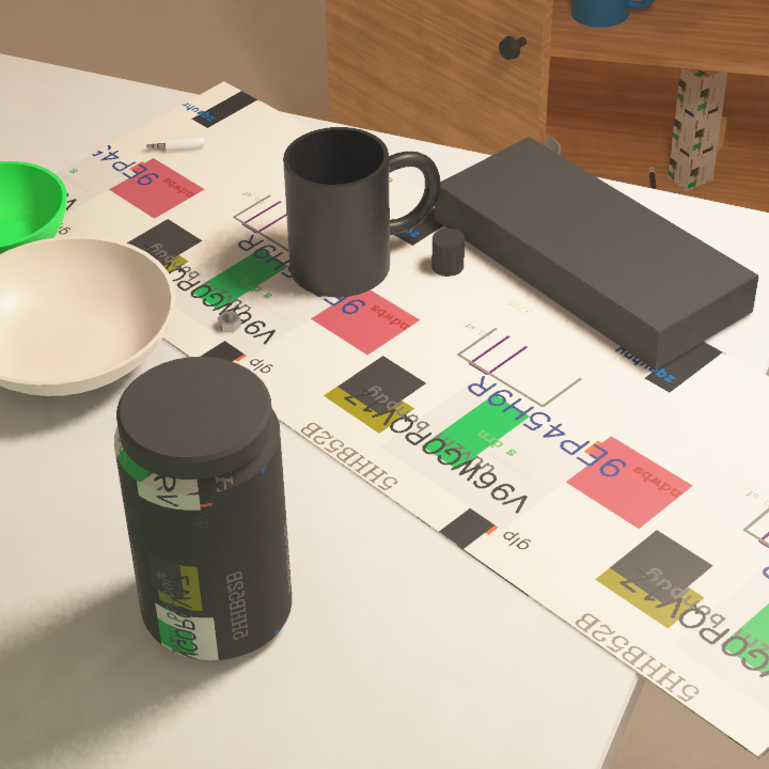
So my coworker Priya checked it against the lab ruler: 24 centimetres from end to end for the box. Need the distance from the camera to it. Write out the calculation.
Actual size ≈ 24.0 cm (from the question)
Endpoints: (460, 172), (720, 330)
Size in the image = √((720 − 460)² + (330 − 172)²) = 304 px
Focal length ≈ 1740 px
Depth = focal length × actual size / size in the image = 1740 × 24.0 / 304 = 137.4 cm
